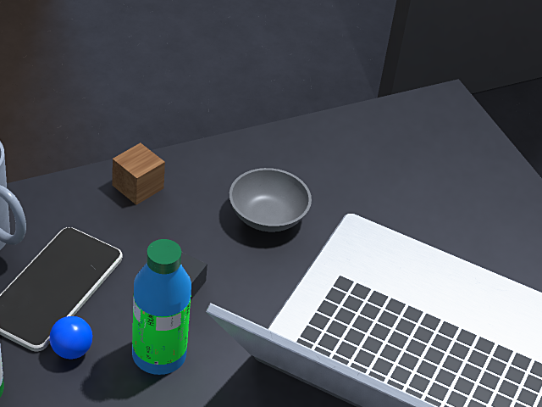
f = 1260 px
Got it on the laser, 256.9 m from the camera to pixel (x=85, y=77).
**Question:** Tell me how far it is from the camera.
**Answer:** That 256.9 m doesn't fit this picture. I'd estimate 256.9 centimeters.

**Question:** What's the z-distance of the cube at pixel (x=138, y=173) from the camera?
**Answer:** 131.6 centimeters or so.

